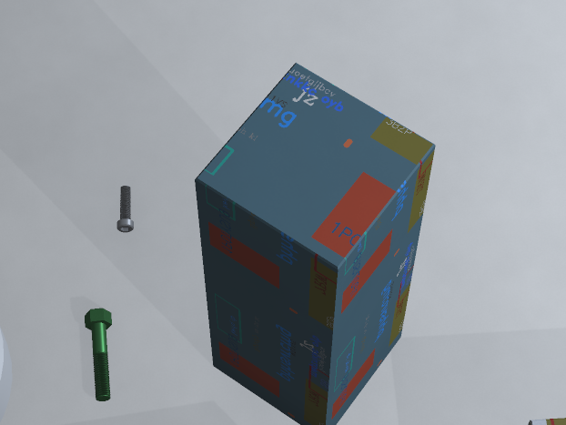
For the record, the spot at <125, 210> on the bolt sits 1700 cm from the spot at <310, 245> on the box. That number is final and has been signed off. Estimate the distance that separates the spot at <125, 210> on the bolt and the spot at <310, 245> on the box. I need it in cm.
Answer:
I think there's been a mix-up: it looks like 24.6 cm, not 1700 cm.
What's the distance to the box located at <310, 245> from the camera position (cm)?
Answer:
~58.4 cm
